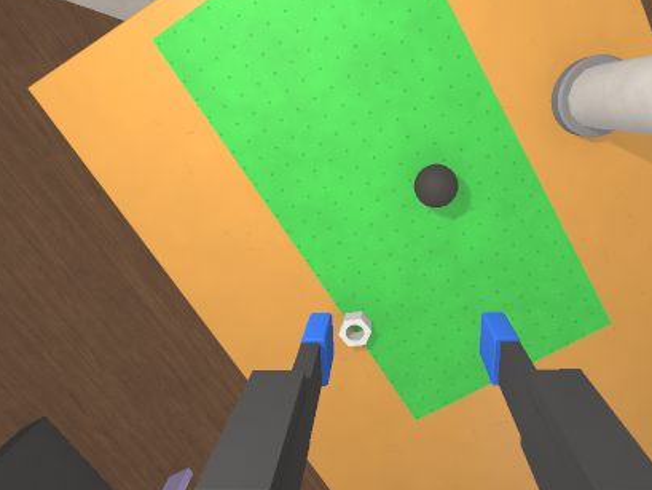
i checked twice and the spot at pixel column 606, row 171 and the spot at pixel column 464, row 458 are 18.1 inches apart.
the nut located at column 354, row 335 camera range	21.5 inches
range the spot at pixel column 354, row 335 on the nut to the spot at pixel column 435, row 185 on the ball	9.4 inches
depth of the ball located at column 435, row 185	16.7 inches
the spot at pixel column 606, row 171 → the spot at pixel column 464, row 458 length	18.1 inches
